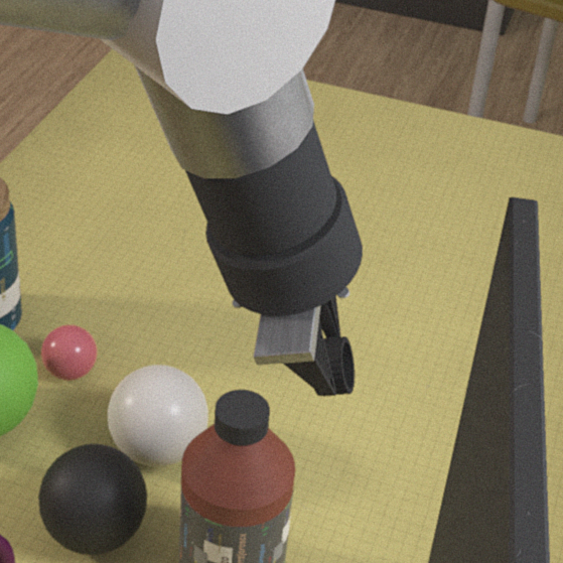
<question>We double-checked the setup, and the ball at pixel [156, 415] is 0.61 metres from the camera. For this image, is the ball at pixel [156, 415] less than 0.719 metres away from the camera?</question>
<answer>Yes</answer>
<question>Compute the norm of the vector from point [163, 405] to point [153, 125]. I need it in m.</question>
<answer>0.349 metres</answer>
